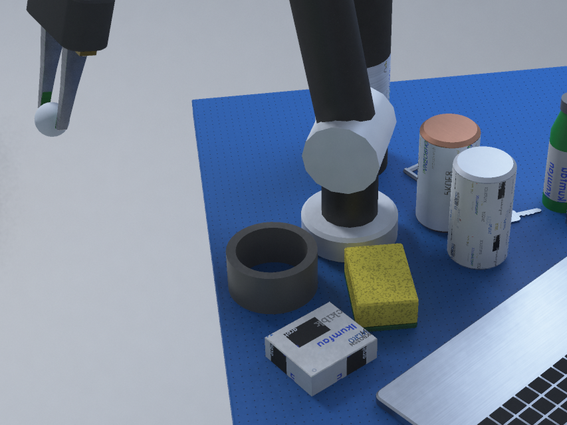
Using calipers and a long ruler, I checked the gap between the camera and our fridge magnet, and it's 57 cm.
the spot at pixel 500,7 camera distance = 362.7 cm
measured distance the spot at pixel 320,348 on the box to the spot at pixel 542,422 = 22 cm
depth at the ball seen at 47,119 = 135.7 cm
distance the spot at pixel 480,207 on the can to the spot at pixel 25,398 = 136.6 cm
